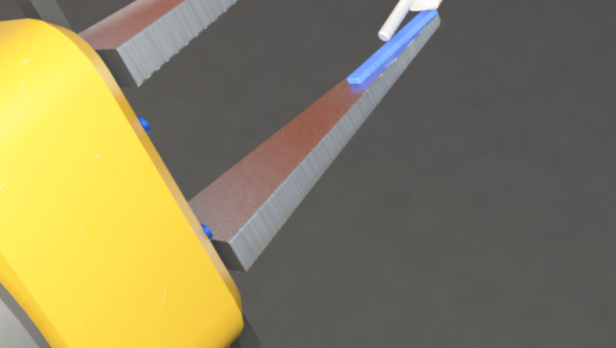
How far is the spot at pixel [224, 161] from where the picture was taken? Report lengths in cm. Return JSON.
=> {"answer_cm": 167}
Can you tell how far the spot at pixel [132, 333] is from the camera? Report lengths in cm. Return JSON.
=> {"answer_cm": 24.3}
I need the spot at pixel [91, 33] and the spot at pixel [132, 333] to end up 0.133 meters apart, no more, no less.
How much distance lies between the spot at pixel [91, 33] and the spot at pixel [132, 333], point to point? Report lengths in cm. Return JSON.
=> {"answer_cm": 8.2}
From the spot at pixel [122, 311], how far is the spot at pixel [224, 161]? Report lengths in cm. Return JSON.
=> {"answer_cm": 143.3}
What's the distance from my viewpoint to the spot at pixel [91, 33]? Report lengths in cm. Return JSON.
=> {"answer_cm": 26.9}
